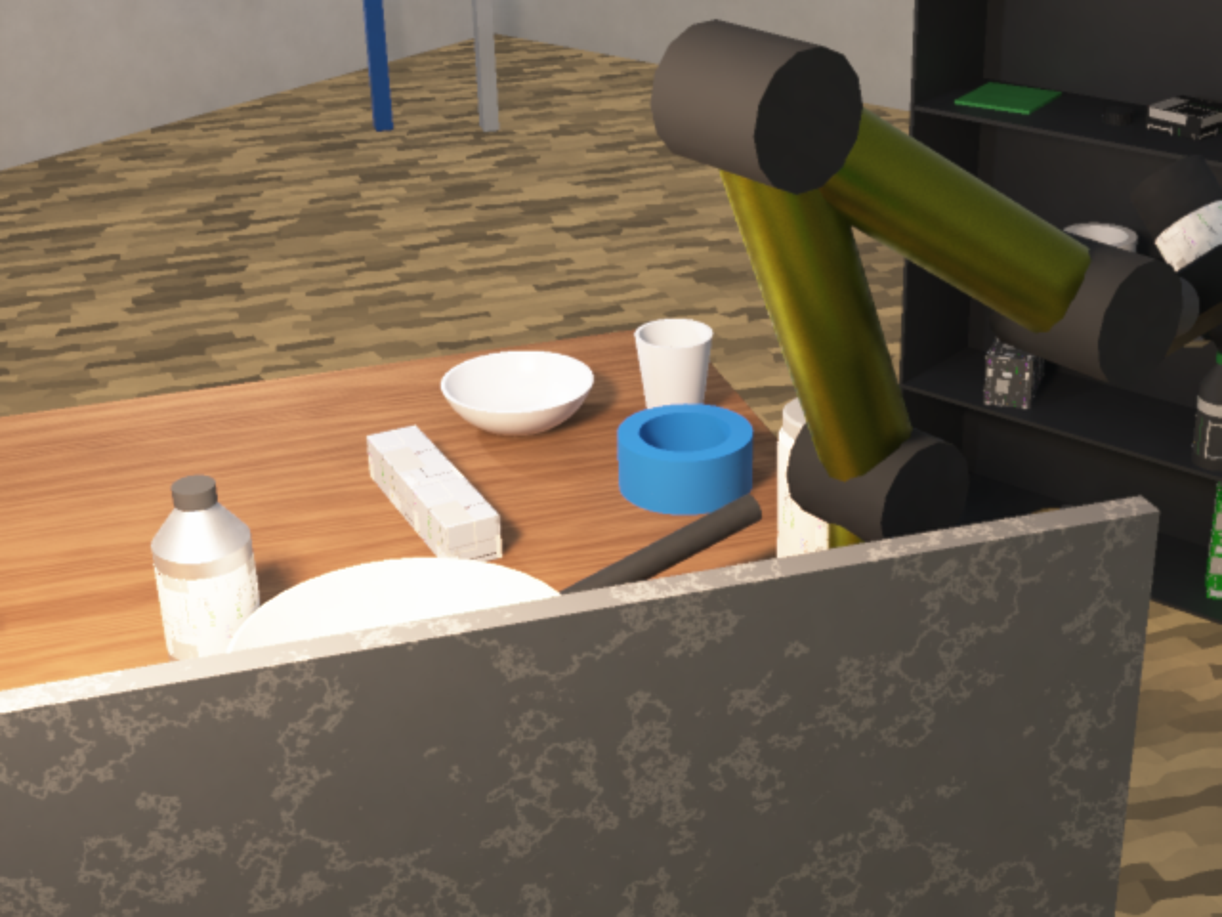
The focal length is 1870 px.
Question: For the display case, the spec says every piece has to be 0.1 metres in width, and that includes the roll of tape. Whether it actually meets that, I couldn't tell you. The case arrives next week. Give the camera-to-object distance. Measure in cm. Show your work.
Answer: True span ≈ 10.7 cm
Endpoints: (619, 459), (751, 459)
Span in the image = 751 − 619 = 132 px
Depth = focal length × true span / span in the image = 1870 × 10.7 / 132 = 151.6 cm
